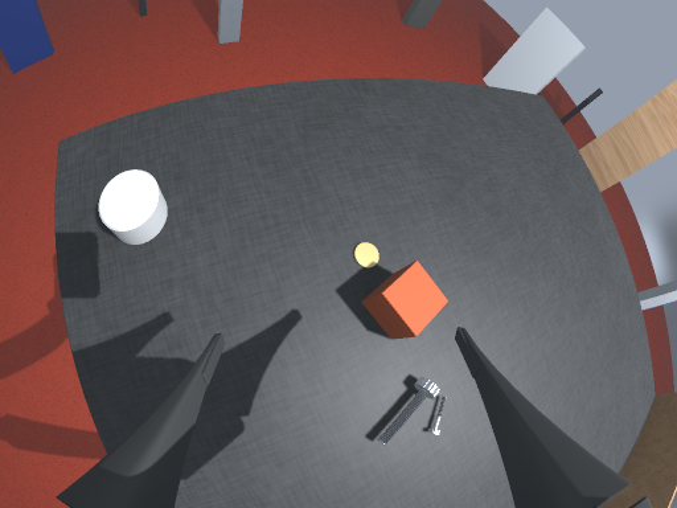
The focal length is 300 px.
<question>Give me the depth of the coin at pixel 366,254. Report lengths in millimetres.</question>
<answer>229</answer>
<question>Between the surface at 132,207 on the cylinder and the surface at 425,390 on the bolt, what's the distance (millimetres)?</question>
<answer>237</answer>
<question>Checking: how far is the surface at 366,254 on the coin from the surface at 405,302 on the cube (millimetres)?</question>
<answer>55</answer>
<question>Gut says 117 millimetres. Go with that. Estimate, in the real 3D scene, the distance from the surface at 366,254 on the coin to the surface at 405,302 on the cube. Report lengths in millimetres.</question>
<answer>55</answer>
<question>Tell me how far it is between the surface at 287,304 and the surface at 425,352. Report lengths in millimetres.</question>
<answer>112</answer>
